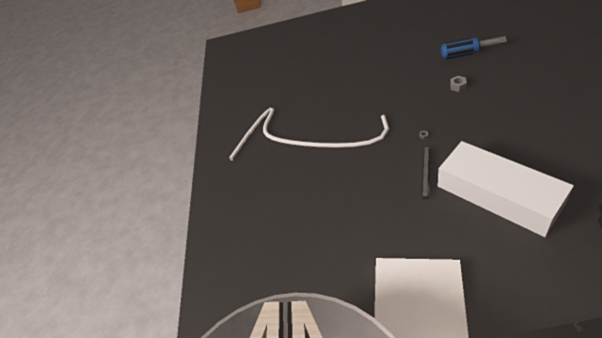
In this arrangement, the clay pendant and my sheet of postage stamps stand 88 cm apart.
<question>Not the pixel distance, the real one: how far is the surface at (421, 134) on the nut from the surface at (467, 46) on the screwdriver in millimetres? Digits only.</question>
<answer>171</answer>
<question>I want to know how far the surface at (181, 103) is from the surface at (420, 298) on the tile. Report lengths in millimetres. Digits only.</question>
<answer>2125</answer>
